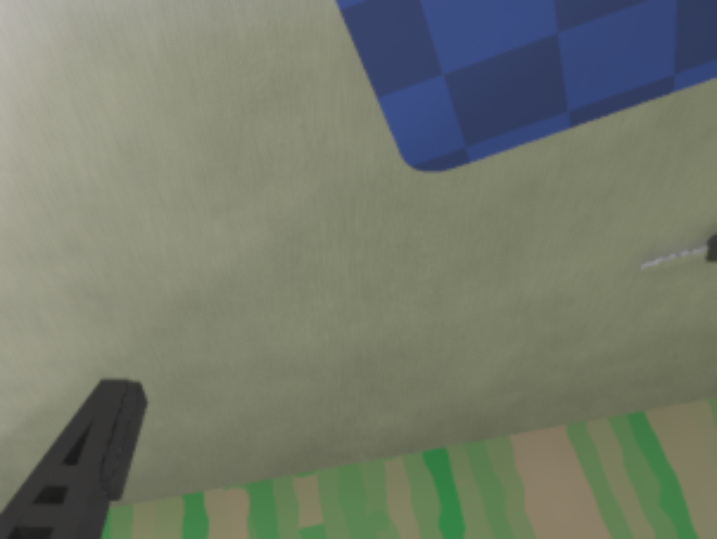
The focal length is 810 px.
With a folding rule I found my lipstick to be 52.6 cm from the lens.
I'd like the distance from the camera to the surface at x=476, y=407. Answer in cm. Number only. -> 46.8
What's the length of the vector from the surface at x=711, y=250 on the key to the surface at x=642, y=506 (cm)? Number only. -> 19.9
